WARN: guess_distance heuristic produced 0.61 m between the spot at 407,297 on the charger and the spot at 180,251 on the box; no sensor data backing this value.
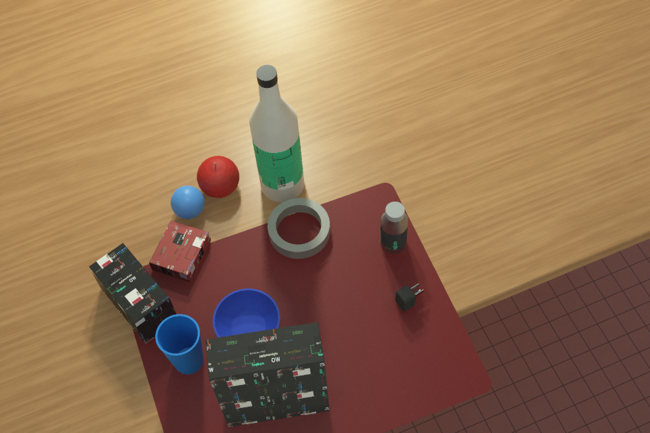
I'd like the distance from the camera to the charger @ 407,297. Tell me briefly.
The charger @ 407,297 sits 1.45 m from the camera.
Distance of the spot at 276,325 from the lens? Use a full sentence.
The camera sees the spot at 276,325 at a depth of 1.45 m.
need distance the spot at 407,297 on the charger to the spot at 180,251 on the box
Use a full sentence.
The spot at 407,297 on the charger and the spot at 180,251 on the box are 0.38 m apart.
